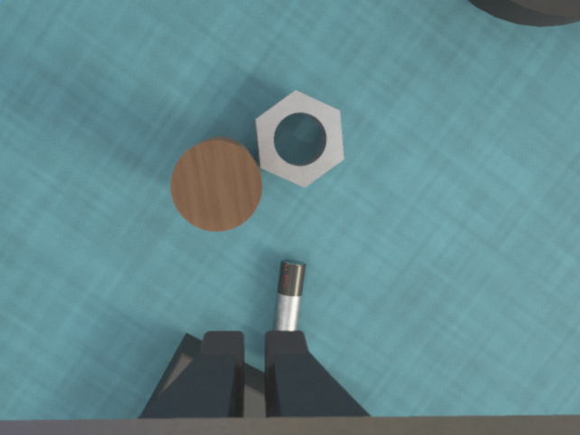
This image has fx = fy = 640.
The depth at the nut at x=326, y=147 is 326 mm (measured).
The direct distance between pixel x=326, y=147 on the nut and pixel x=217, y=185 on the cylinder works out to 91 mm.
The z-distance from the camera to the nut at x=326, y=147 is 326 mm.
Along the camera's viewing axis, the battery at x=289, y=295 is 344 mm out.
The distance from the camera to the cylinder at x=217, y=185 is 253 mm.
